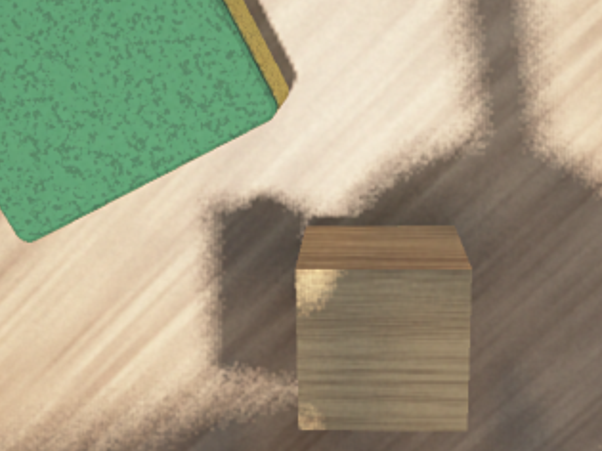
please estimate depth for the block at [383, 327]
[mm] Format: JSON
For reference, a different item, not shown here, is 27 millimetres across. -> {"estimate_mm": 203}
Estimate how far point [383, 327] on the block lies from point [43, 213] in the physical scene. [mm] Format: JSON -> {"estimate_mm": 79}
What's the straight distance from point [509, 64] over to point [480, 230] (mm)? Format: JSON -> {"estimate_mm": 43}
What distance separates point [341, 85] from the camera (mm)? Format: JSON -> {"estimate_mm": 229}
